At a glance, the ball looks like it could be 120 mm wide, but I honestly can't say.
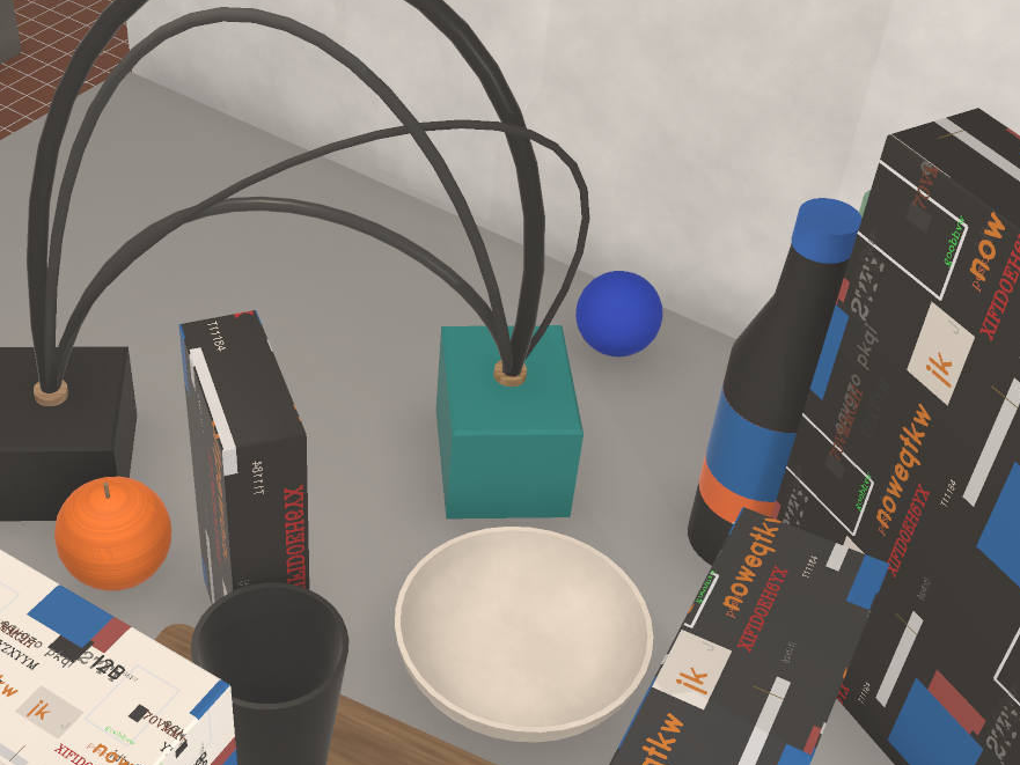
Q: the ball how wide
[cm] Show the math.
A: Distance ≈ 93.3 cm
Endpoints: (575, 313), (661, 313)
Apparent size = 661 - 575 = 86 px
Focal length ≈ 1440 px
Physical size = distance × apparent size / focal length = 93.3 × 86 / 1440 = 5.6 cm
